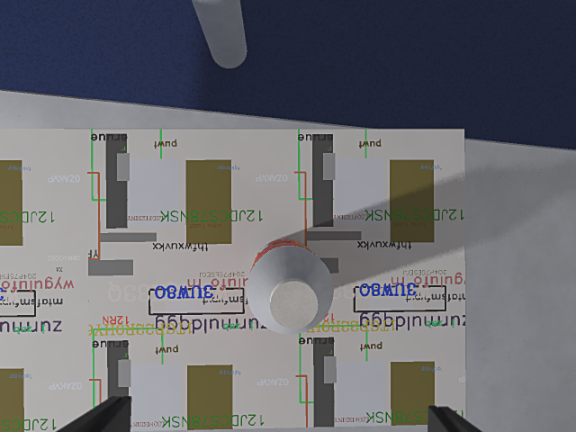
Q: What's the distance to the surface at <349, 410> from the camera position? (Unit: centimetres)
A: ~48.7 cm.
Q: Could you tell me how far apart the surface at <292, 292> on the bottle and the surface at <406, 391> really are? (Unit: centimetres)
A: ~25.8 cm.
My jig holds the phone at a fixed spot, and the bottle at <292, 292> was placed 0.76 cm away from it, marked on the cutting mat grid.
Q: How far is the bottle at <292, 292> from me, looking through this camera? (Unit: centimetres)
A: That 0.76 cm doesn't fit this picture. I'd estimate 30 cm.
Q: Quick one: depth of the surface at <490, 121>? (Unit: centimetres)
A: ~124.5 cm.
